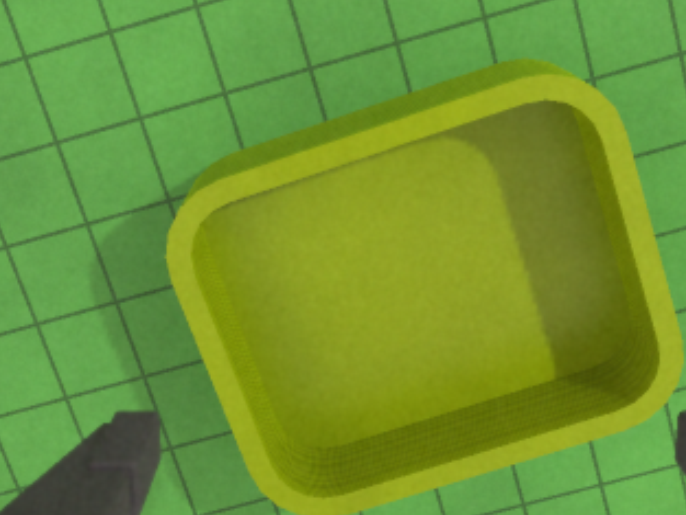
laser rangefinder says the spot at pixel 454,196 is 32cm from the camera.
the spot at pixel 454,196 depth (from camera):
32cm.
